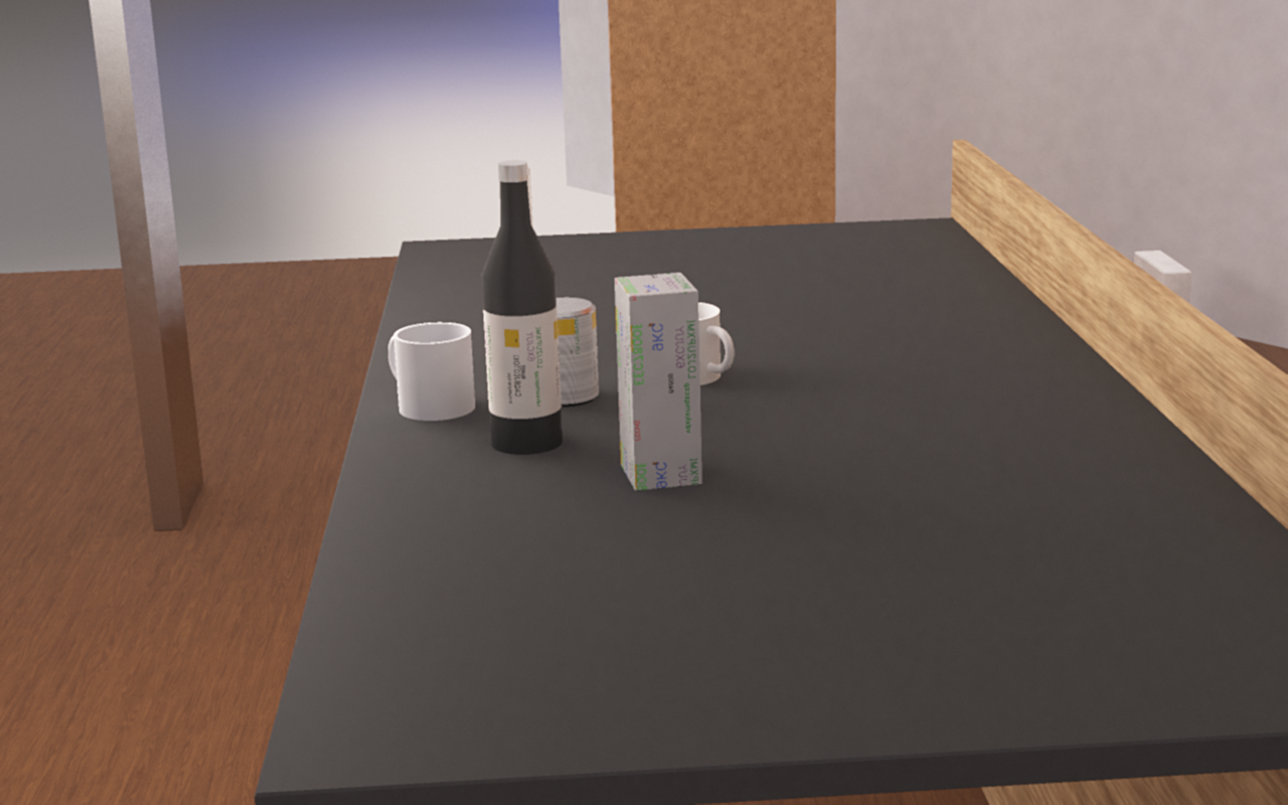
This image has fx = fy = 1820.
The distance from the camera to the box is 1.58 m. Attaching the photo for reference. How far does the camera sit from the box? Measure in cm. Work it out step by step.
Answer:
Distance from the camera = 158.0 cm (given)
There's nothing to calculate: the depth is 158.0 cm.
